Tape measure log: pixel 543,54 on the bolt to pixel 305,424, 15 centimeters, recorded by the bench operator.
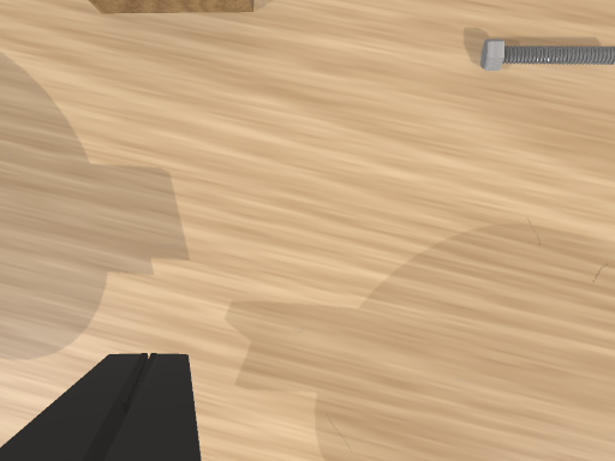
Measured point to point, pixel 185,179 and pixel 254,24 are 6 centimeters apart.
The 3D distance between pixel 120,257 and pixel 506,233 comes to 14 centimeters.
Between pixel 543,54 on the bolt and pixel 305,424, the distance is 15 centimeters.
